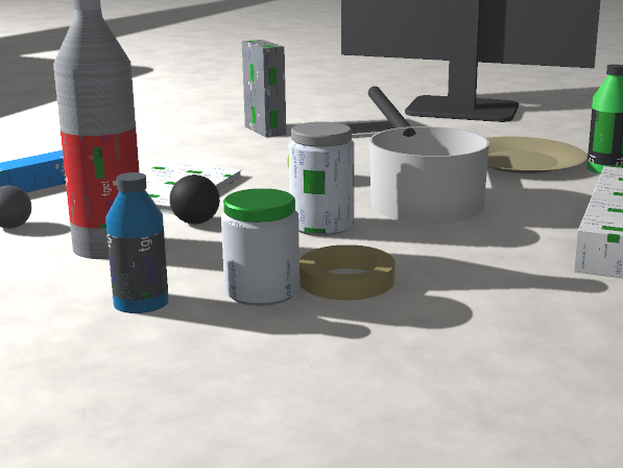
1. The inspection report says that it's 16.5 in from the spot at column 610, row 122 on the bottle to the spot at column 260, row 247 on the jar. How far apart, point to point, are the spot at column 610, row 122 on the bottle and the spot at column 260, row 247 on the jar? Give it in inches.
16.5 in.
